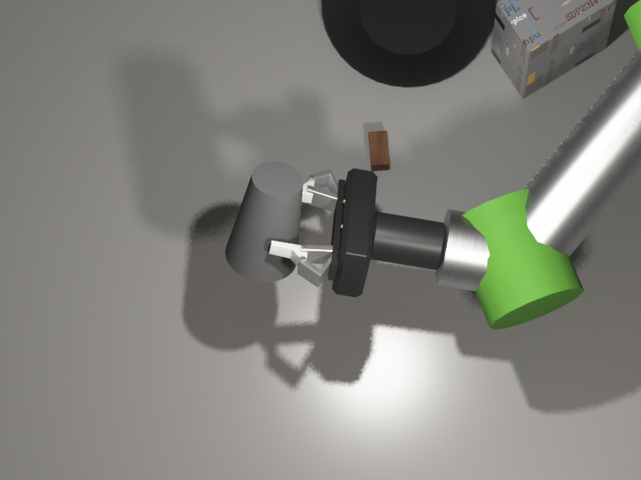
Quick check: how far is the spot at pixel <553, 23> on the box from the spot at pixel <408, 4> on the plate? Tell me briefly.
Around 0.22 m.

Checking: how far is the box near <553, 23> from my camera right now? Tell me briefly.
Around 2.83 m.

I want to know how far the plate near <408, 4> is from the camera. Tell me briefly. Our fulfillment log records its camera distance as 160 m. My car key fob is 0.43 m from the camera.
Roughly 3 m. The 160 m figure must have the wrong number or unit.

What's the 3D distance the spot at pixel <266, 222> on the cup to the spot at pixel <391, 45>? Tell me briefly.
My estimate is 0.35 m.

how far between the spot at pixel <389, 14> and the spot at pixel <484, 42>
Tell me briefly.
I'd say 0.1 m.

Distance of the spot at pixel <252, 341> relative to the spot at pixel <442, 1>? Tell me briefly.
It comes to 0.4 m.

